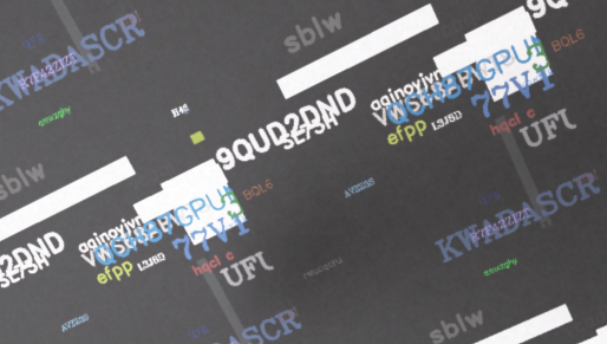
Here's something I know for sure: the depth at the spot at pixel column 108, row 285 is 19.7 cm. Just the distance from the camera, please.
19.7 cm
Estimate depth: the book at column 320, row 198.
~18.9 cm
